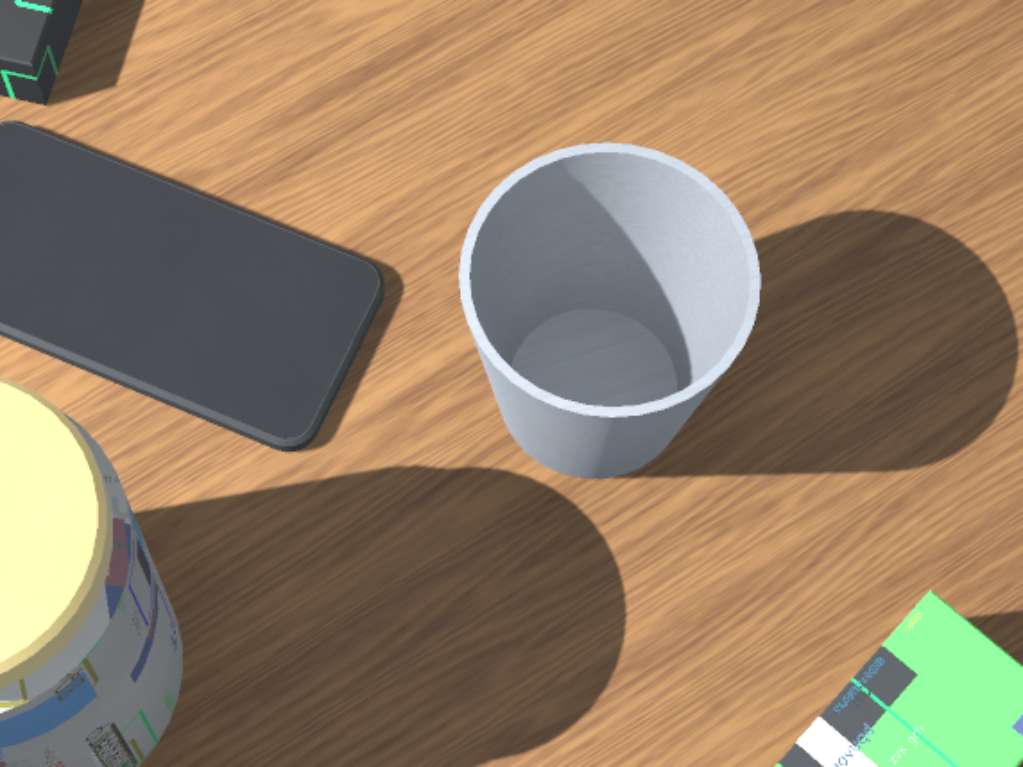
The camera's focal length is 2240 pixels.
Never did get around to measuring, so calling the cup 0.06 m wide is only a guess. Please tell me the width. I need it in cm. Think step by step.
Depth ~ 62.8 cm
Opposite edges: (481, 208), (710, 389)
Apparent span = sqrt((710 - 481)**2 + (389 - 208)**2) = 292 px
Physical span = depth * apparent span / focal length = 62.8 * 292 / 2240 = 8.2 cm
